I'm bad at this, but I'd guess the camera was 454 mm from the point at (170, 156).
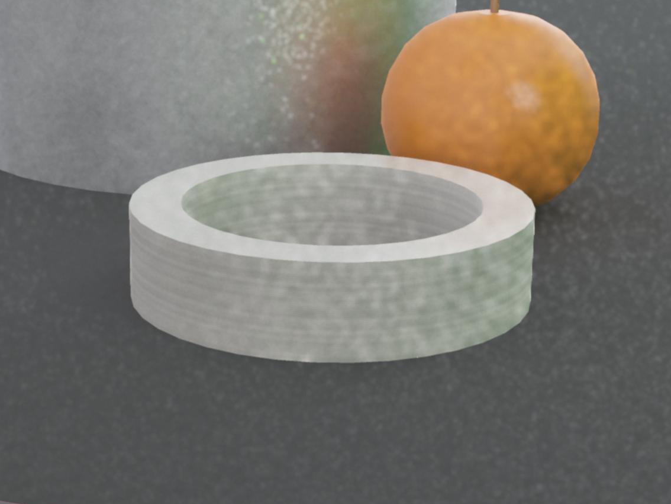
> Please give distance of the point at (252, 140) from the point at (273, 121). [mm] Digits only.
8
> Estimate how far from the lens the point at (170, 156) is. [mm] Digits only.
539
